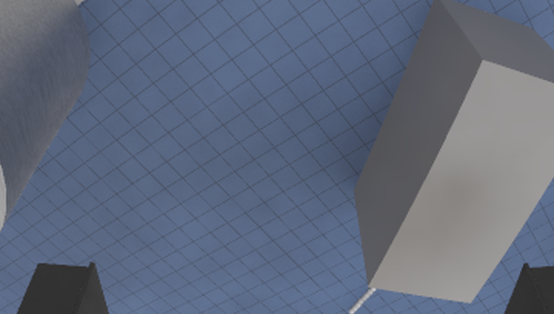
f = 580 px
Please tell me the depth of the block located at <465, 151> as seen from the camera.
roughly 17.2 centimetres
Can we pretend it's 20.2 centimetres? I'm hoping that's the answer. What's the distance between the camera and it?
roughly 17.2 centimetres
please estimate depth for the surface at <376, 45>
roughly 21.5 centimetres
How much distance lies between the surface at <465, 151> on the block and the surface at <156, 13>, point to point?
roughly 12.2 centimetres
